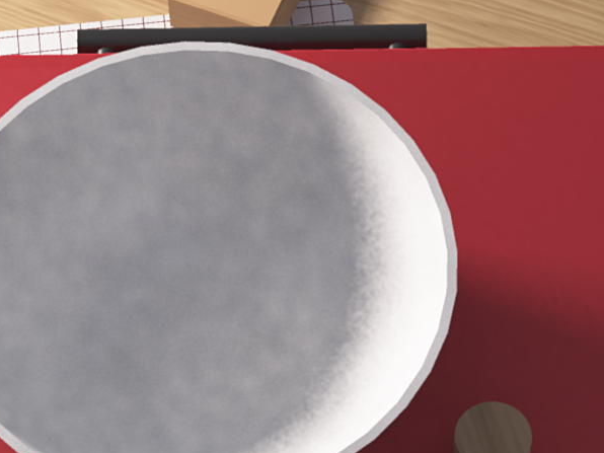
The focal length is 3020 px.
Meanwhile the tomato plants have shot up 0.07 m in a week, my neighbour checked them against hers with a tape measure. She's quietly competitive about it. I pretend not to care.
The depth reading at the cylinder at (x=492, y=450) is 0.88 m.
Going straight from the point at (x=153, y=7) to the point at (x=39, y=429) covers 0.48 m.
